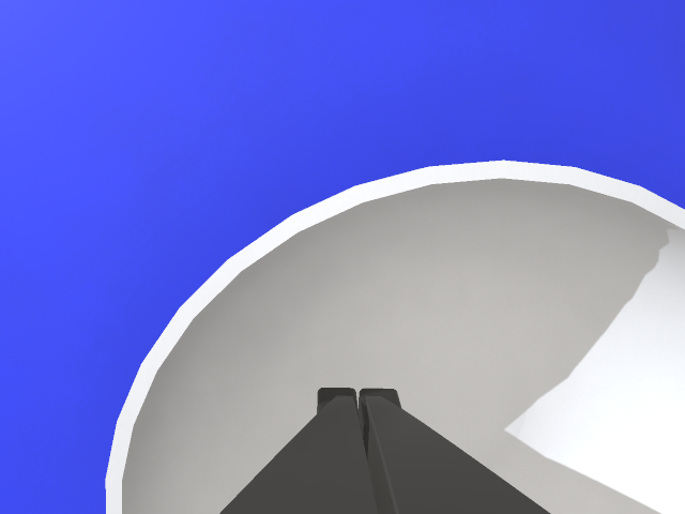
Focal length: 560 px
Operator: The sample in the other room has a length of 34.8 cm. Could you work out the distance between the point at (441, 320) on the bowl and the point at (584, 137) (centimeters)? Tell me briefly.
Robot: I'd say 5.8 cm.
